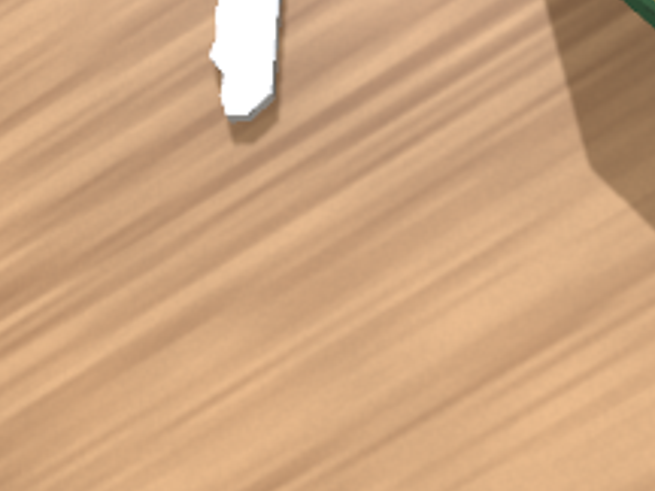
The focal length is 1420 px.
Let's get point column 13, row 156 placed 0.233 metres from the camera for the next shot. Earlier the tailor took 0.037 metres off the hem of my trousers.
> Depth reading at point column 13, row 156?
0.188 metres
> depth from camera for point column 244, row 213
0.179 metres
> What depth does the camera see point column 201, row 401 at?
0.173 metres
